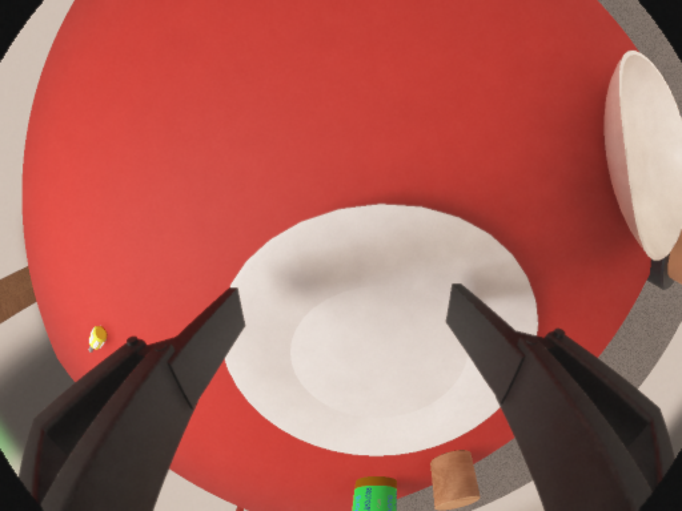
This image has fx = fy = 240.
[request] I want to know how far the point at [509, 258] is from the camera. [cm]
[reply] 10.9 centimetres.
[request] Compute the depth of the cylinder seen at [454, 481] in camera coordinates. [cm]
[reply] 15.8 centimetres.
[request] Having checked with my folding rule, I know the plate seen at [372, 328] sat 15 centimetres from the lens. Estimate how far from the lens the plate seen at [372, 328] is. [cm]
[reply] 15 centimetres.
